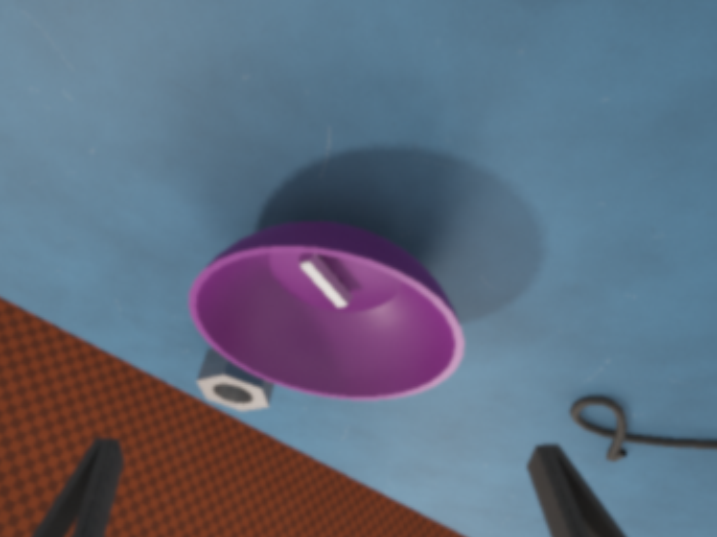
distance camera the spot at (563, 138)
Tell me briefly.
Around 18.9cm.
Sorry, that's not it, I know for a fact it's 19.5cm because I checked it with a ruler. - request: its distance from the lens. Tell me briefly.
According to the information above, 19.5cm.
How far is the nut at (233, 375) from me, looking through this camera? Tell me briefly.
Depth: 32.5cm.
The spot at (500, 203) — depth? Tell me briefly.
22.1cm.
